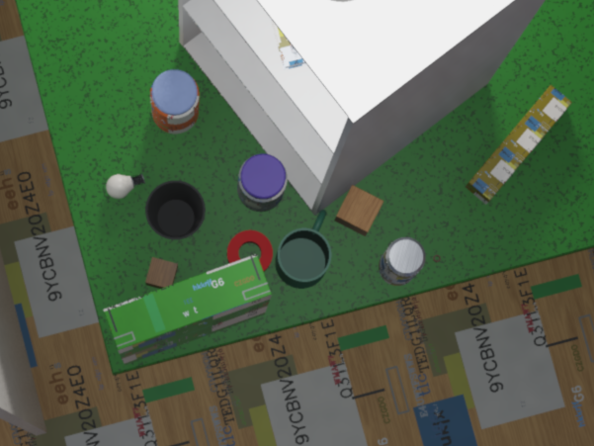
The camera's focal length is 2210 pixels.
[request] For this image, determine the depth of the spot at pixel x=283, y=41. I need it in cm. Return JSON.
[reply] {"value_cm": 259}
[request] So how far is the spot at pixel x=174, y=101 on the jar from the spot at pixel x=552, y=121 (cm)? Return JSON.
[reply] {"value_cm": 53}
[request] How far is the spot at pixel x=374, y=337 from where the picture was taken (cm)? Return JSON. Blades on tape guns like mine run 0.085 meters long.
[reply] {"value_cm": 396}
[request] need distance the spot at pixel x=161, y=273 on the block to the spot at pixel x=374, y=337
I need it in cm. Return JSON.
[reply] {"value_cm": 98}
